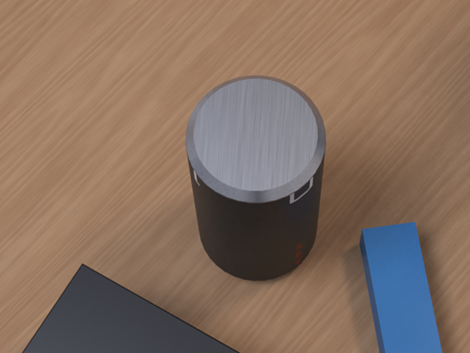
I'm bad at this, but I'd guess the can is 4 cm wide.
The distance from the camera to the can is 54.3 cm.
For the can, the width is 6.2 cm.
